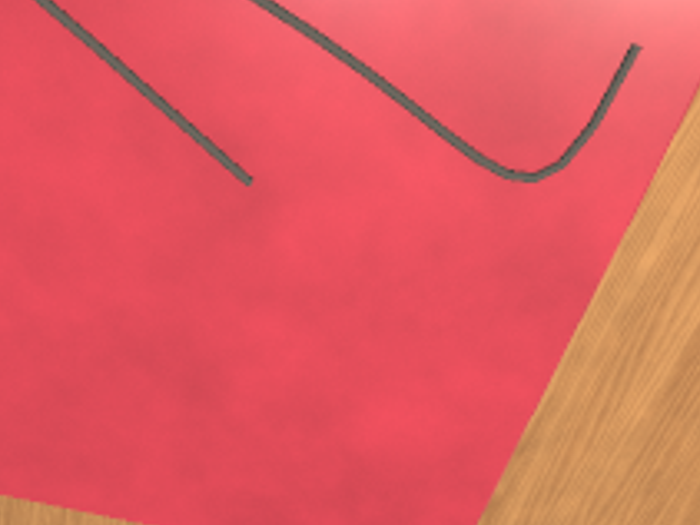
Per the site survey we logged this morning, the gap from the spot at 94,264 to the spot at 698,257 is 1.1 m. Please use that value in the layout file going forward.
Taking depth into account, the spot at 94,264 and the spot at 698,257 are 1.1 m apart.
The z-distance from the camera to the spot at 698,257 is 1.279 m.
